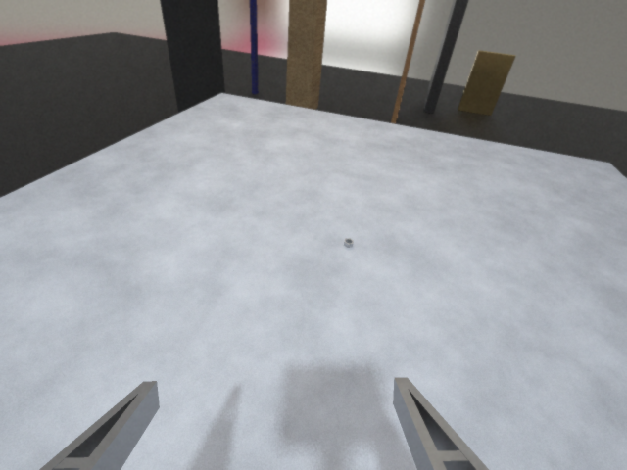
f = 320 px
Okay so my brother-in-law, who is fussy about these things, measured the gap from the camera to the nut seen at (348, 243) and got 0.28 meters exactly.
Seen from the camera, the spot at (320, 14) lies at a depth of 1.881 meters.
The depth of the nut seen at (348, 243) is 0.28 meters.
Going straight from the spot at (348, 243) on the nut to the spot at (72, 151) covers 1.713 meters.
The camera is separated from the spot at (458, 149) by 0.486 meters.
